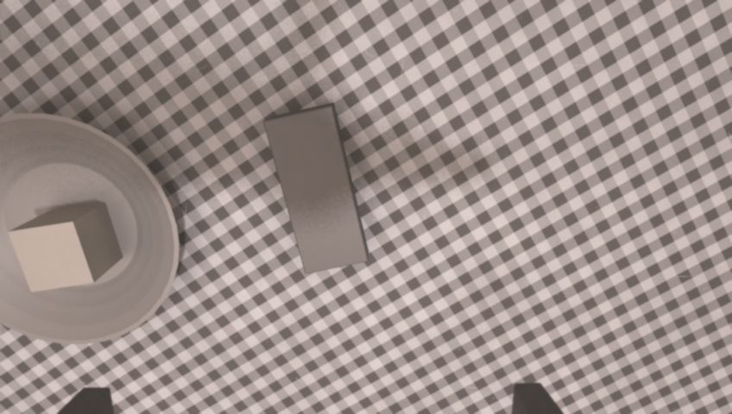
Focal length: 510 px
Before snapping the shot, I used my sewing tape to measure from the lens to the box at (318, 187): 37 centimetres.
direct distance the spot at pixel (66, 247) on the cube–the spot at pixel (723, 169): 48.8 centimetres
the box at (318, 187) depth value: 37 centimetres
